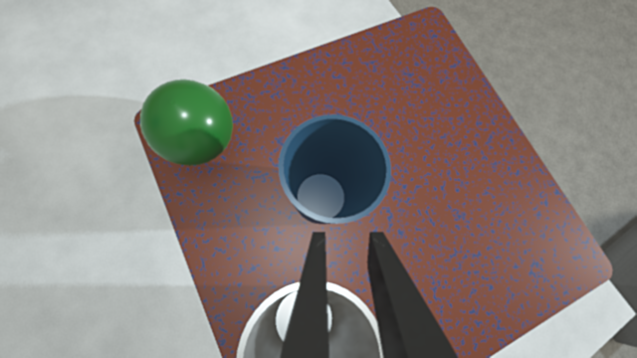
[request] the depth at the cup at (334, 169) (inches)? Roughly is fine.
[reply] 10
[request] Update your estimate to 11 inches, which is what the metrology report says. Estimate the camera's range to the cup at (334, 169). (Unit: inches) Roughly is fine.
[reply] 11
